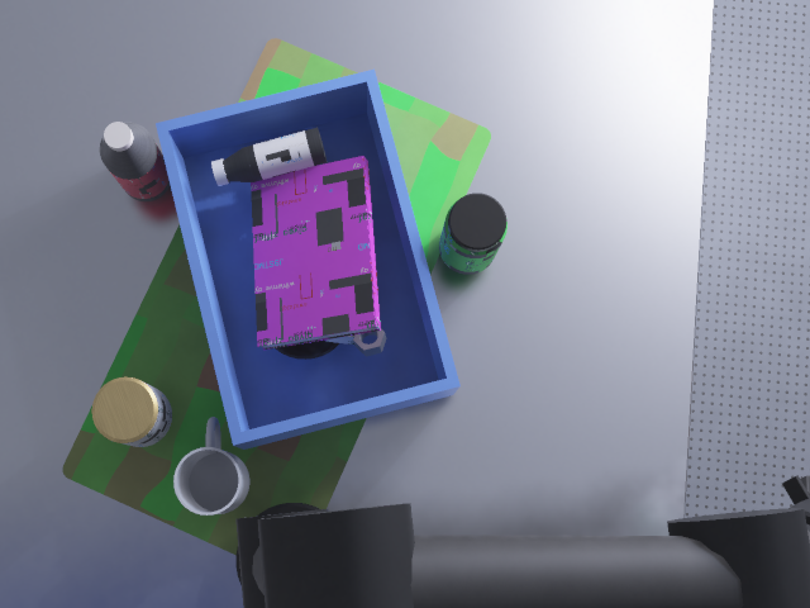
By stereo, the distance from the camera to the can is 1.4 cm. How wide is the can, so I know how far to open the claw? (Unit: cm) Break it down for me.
1.4 cm can't be right, so I'll go by the picture.
Distance from the camera ≈ 137.8 cm
Endpoints: (118, 441), (146, 384)
Apparent span = √((146 − 118)² + (441 − 384)²) = 64 px
Focal length ≈ 1240 px
Physical span = distance from the camera × apparent span ÷ focal length = 137.8 × 64 ÷ 1240 = 7.1 cm
